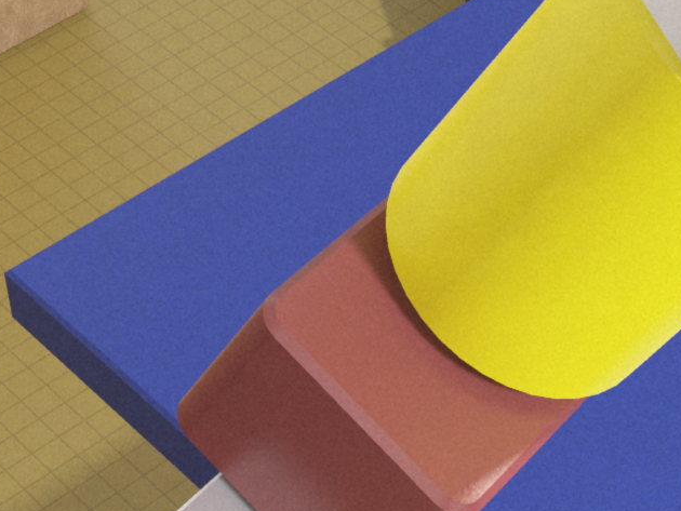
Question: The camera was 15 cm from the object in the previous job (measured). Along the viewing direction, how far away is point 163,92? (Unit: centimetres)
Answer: 209.4 cm

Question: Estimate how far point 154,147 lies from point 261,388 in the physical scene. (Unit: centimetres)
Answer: 171.2 cm

